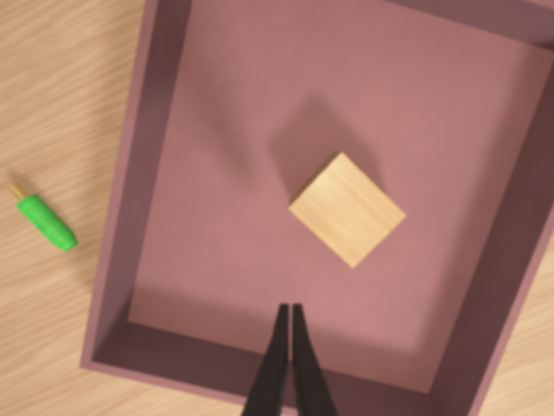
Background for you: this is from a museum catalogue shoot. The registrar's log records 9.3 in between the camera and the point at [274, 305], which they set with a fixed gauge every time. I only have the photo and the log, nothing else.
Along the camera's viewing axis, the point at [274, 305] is 9.3 in out.
